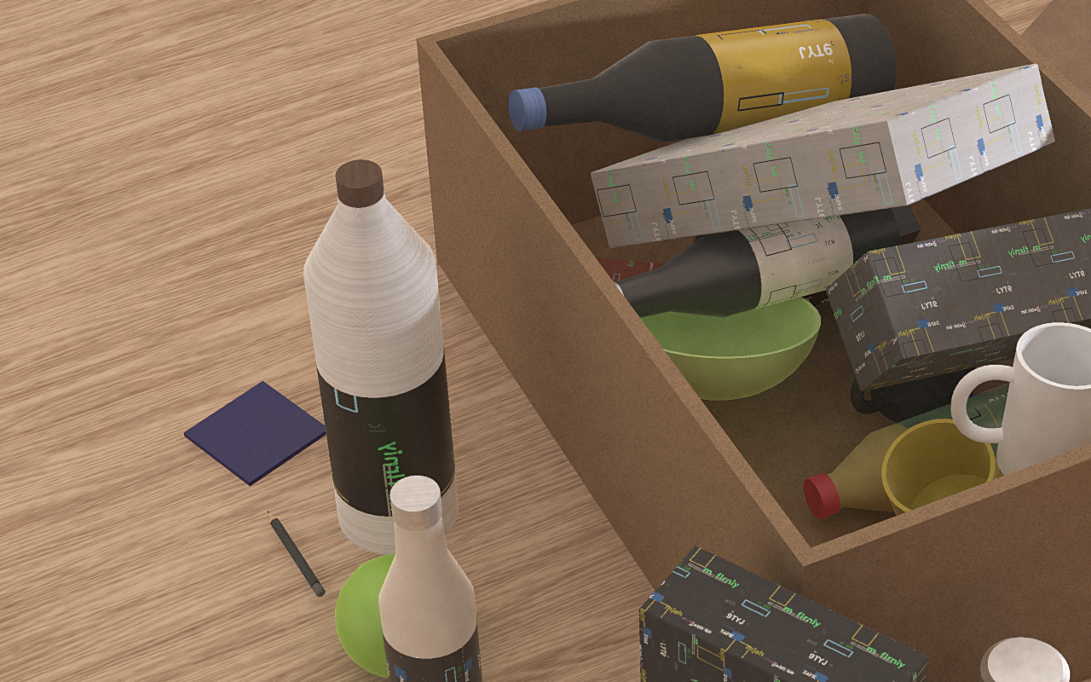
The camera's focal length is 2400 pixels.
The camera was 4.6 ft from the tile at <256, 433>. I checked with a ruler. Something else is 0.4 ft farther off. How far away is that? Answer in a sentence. That comes to 5 ft.
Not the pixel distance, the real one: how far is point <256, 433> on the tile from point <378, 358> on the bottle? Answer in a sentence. The distance from point <256, 433> on the tile to point <378, 358> on the bottle is 0.6 ft.
